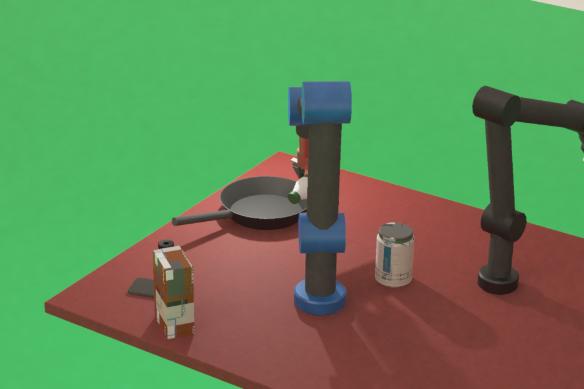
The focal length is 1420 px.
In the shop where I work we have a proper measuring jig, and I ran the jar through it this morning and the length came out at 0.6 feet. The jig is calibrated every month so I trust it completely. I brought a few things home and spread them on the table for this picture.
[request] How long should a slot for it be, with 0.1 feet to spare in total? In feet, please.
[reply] 0.7 feet
